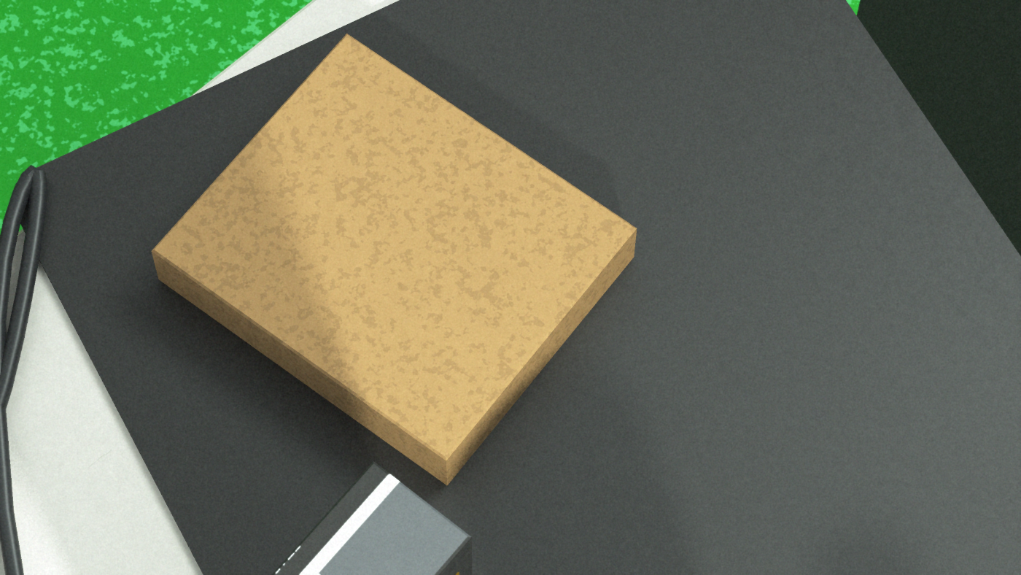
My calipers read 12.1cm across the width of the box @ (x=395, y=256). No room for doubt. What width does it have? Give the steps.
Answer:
True span ≈ 12.1 cm (from the question)
So the width is 12.1 cm.
